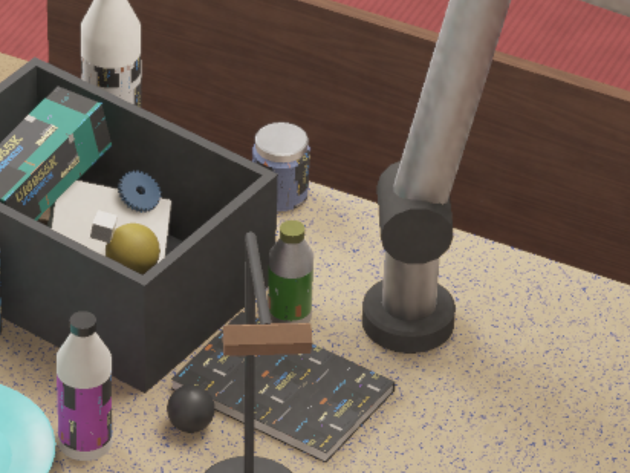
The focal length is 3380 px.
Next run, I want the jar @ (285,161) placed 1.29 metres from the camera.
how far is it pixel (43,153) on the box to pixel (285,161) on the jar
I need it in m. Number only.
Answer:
0.33
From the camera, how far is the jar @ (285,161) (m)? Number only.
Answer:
4.23
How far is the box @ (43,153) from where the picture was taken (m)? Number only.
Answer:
4.09
